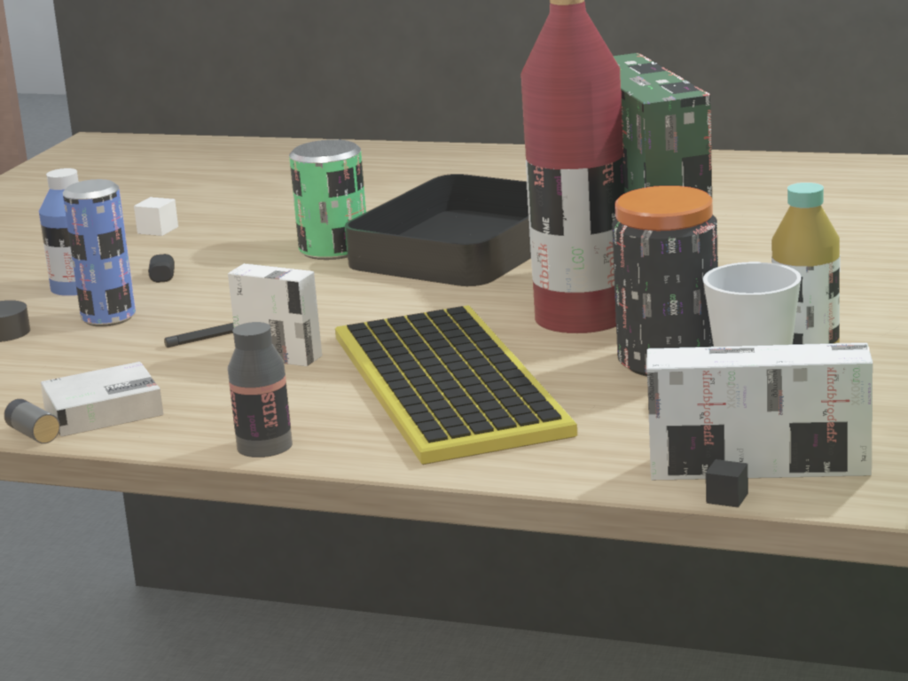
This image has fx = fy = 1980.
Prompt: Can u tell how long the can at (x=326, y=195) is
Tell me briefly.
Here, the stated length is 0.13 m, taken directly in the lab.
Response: According to the information above, 0.13 m.

